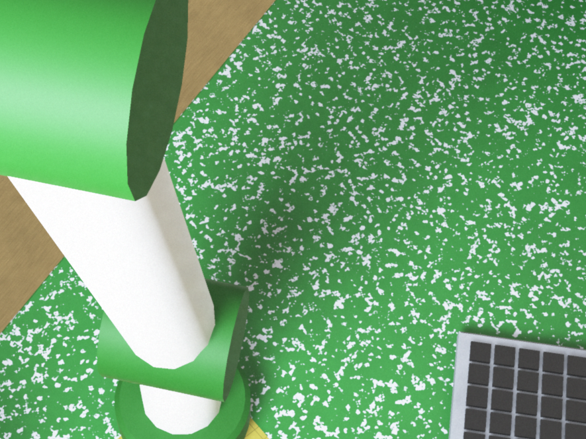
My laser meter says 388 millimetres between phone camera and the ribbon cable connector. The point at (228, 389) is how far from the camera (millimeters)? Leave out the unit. 814
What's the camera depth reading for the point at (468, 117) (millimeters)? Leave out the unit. 1089
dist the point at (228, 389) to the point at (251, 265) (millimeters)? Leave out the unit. 205
